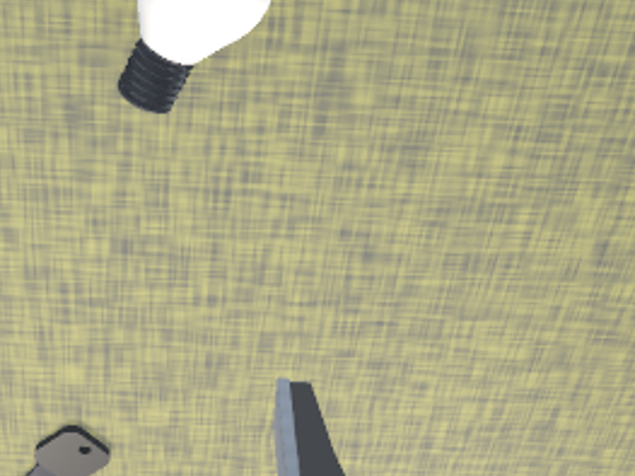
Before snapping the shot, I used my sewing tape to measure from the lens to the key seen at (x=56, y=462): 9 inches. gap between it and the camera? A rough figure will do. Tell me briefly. The distance from the camera to the key seen at (x=56, y=462) is 9 inches.
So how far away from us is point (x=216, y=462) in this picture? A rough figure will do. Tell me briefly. The range from the camera to point (x=216, y=462) is 9 inches.
